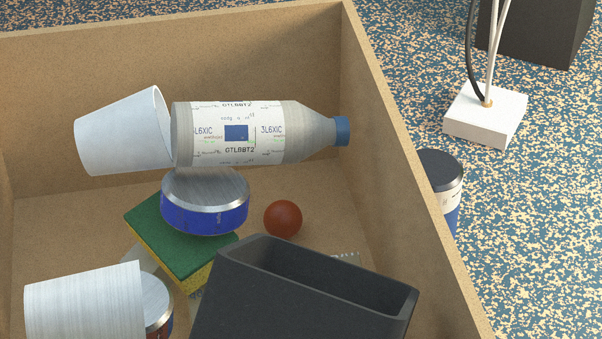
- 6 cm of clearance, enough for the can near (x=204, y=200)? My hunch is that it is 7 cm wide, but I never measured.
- No.
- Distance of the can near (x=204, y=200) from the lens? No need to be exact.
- 94 cm.
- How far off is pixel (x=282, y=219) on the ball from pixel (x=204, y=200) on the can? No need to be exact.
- 16 cm.
